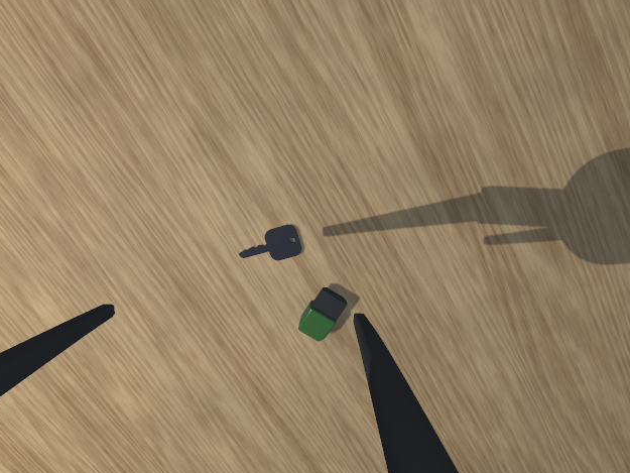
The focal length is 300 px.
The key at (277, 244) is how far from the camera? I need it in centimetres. ~23.4 centimetres.
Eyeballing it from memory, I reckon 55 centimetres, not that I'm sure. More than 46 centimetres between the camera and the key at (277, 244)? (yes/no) No.
